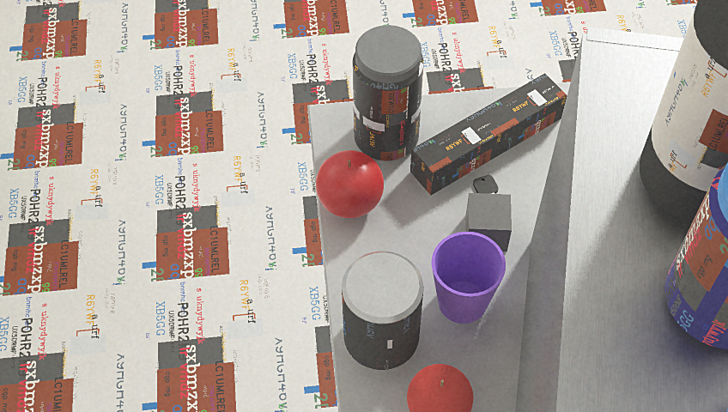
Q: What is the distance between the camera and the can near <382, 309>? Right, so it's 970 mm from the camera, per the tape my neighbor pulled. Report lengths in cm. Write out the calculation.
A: Distance from the camera ≈ 97.0 cm, as given
Answer: 97.0 cm
